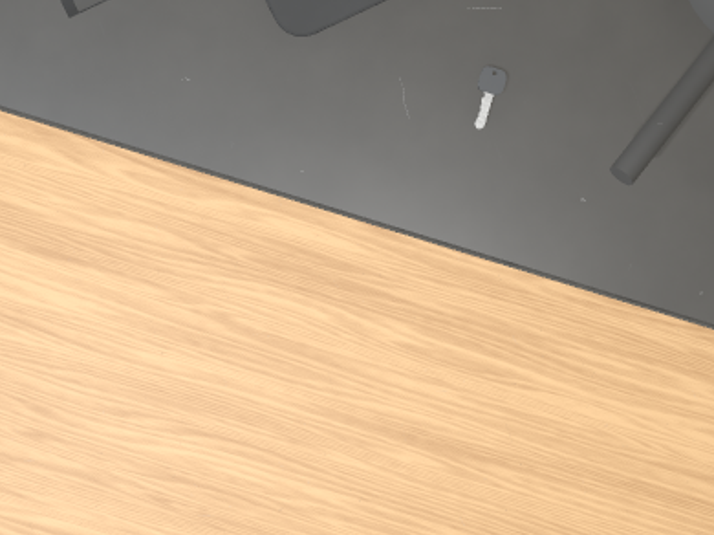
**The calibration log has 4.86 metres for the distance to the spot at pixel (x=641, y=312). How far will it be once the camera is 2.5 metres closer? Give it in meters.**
2.36 metres

